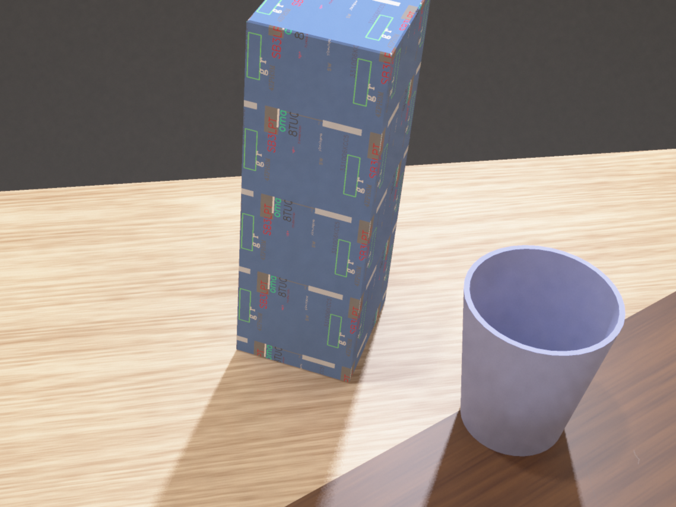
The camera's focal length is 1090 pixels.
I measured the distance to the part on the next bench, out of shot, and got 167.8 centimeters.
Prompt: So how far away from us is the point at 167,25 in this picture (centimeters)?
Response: 263.1 centimeters.

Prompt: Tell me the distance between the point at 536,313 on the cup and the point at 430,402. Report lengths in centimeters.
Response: 7.8 centimeters.

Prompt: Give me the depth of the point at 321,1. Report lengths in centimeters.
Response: 51.9 centimeters.

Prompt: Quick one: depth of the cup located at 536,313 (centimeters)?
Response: 60.6 centimeters.

